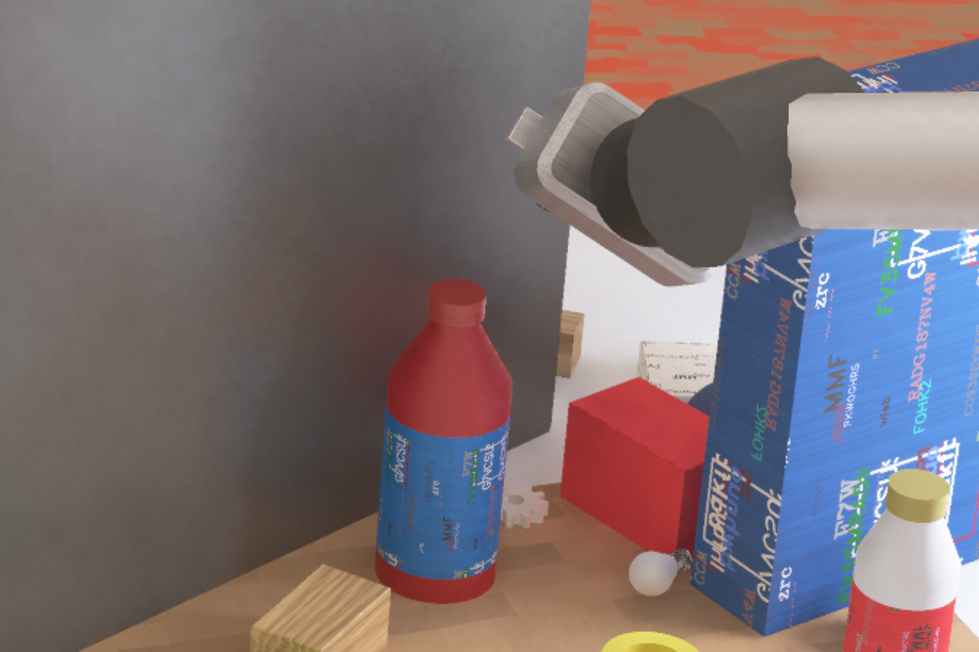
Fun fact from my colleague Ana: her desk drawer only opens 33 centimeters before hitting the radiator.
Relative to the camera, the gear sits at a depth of 197 centimeters.
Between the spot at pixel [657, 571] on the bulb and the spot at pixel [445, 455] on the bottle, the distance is 14 centimeters.
